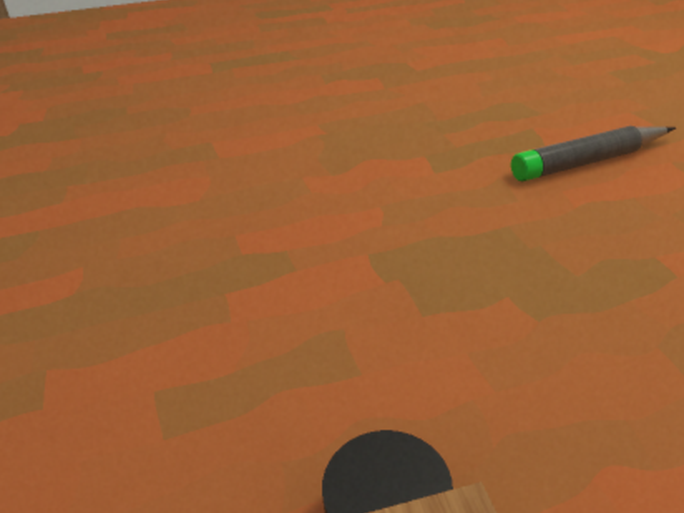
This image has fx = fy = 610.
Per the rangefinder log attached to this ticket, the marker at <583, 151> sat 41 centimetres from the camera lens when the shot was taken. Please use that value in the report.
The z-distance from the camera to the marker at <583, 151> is 41 centimetres.
